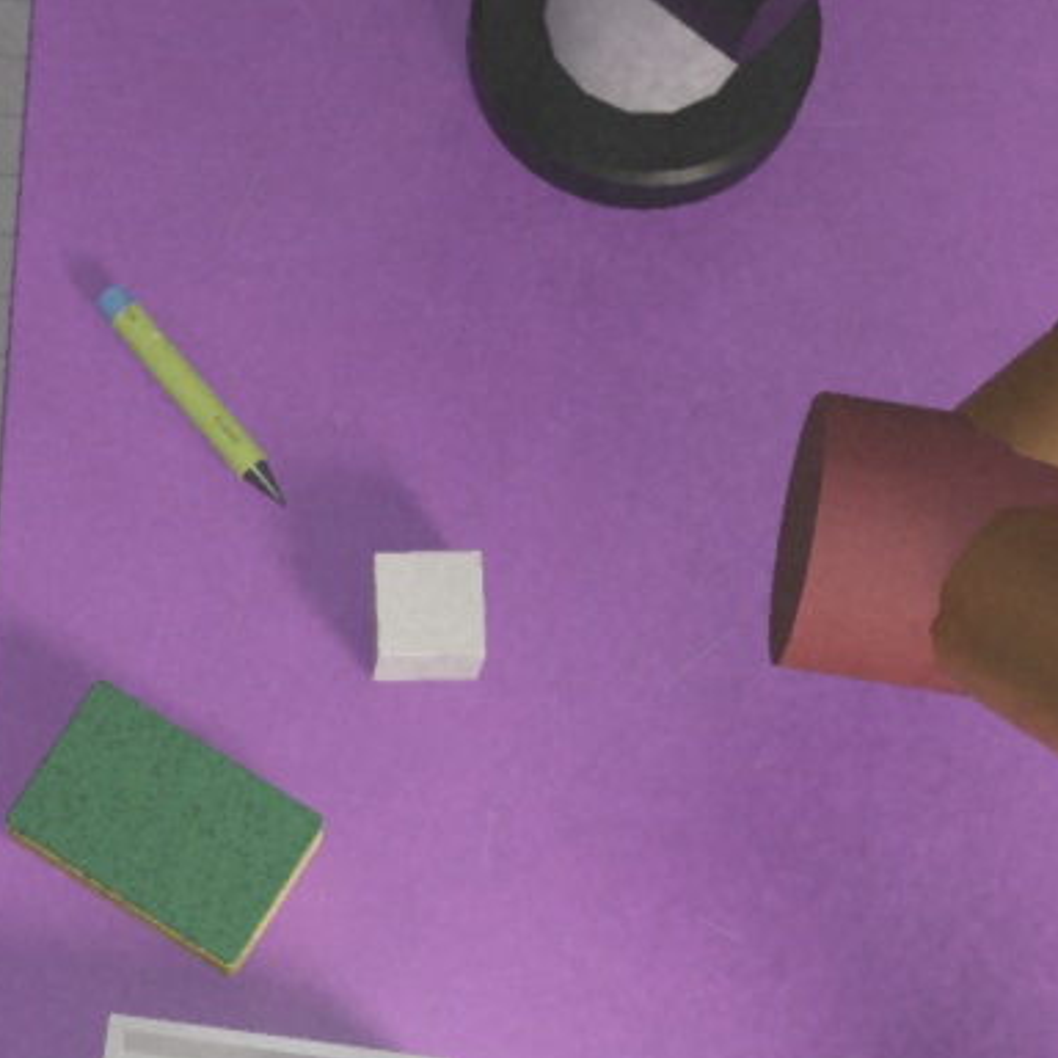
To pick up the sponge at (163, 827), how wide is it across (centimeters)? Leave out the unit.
7
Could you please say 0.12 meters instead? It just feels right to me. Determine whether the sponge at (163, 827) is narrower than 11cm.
yes
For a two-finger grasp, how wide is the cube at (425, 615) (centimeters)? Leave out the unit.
4
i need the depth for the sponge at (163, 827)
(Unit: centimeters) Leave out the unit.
137
